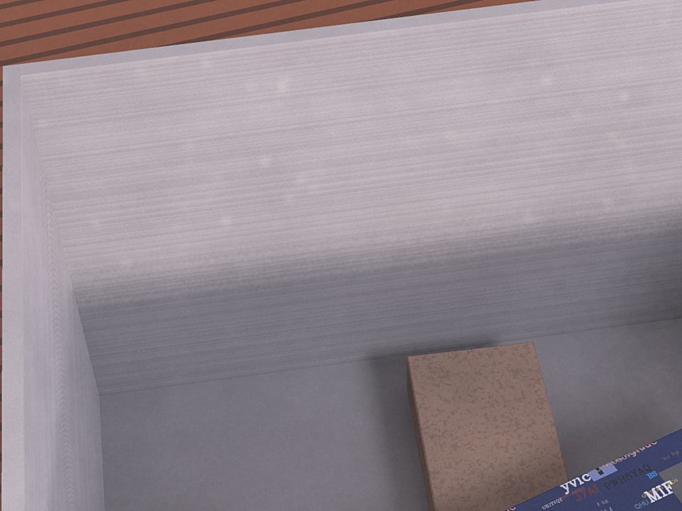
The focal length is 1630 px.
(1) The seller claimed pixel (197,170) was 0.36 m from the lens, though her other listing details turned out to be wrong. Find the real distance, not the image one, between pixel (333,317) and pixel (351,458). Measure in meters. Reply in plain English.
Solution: Roughly 0.07 m.
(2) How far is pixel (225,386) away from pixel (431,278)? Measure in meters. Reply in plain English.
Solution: approx 0.122 m
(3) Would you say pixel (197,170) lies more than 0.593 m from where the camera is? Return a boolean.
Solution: True
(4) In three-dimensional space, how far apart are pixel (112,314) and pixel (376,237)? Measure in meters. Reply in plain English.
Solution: It's about 0.133 m.
